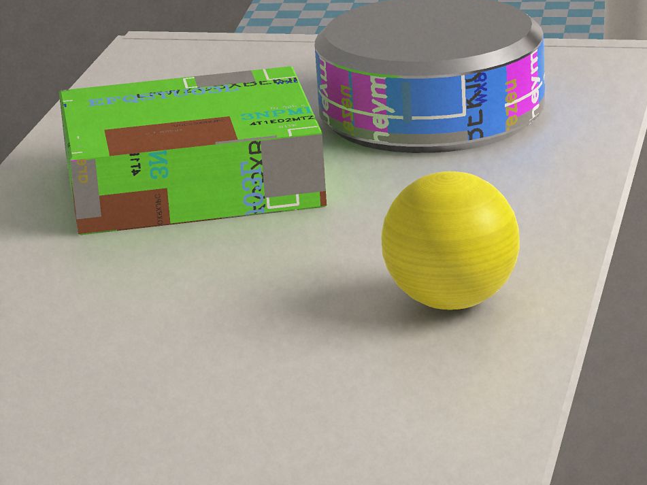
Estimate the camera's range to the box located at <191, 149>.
Roughly 81 cm
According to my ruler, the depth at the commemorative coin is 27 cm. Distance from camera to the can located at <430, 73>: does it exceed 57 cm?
Yes
